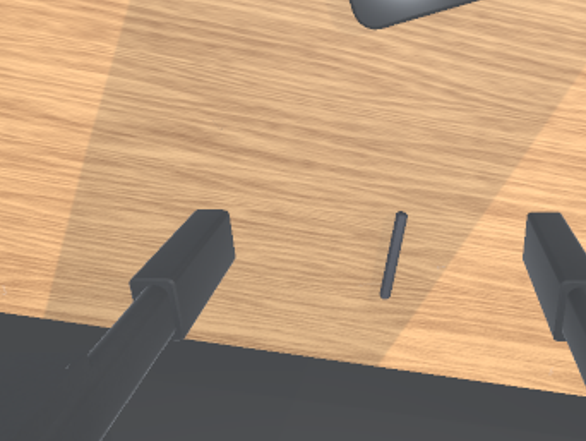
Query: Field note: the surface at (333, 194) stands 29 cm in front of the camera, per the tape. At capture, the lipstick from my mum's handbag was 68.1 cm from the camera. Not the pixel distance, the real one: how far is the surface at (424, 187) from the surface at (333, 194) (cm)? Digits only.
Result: 5.4
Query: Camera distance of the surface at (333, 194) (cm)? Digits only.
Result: 29
